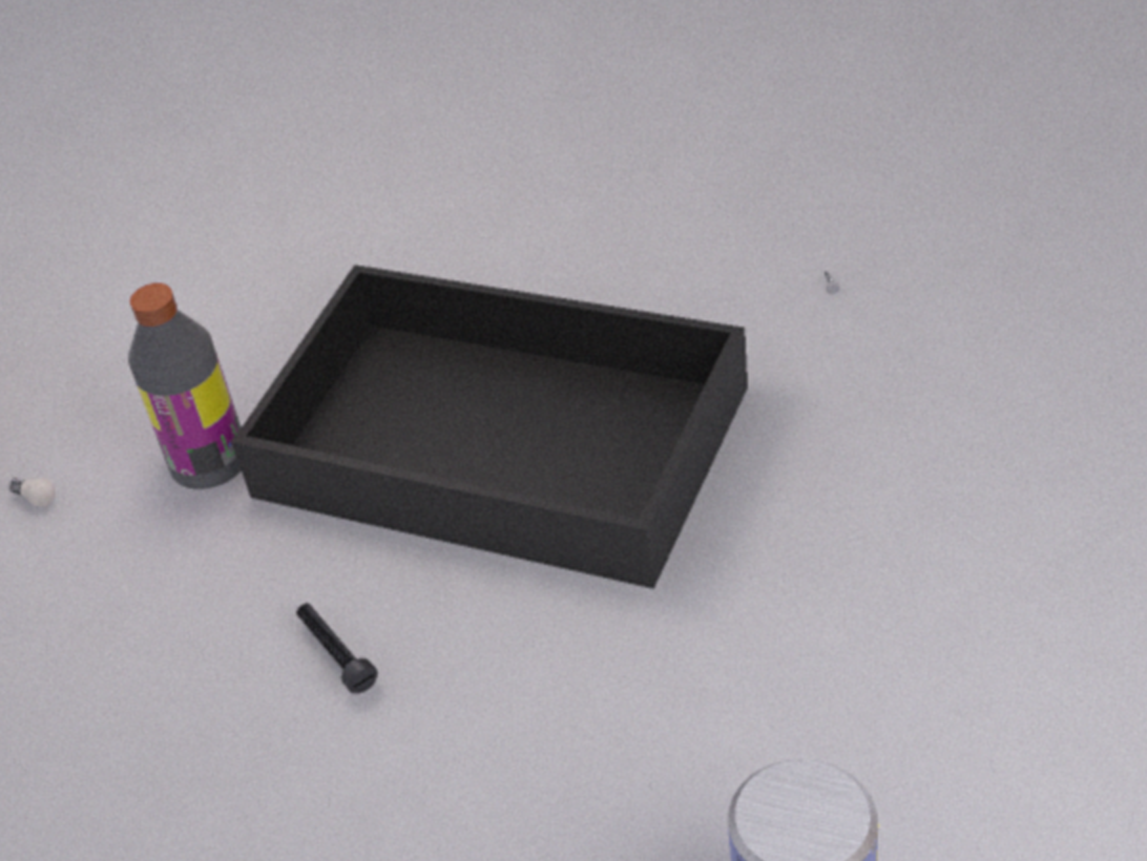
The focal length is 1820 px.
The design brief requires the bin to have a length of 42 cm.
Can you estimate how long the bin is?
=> approximately 31 cm
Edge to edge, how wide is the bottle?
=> approximately 6 cm
